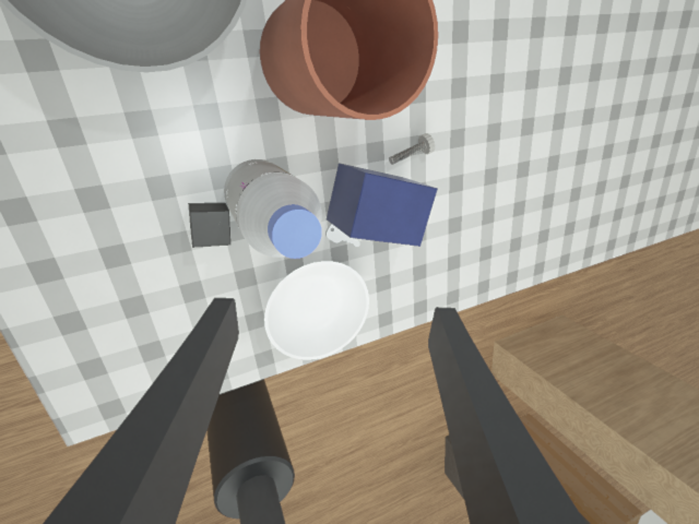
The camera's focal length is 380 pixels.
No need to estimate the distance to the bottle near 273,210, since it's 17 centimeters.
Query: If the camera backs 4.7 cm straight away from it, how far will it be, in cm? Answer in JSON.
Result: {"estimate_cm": 21.7}
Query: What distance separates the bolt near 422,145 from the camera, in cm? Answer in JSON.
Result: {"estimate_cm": 26.7}
